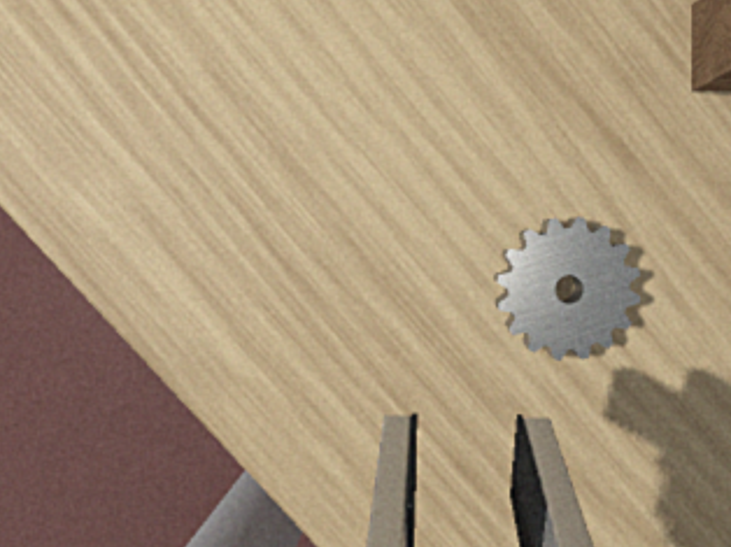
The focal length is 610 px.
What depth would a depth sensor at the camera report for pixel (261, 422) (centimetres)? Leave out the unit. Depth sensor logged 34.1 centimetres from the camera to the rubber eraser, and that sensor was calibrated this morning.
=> 26.3
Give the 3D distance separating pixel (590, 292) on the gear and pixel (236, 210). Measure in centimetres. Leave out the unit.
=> 14.7
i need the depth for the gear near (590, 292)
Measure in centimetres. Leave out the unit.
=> 23
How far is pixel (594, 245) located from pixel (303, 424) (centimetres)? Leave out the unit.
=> 14.2
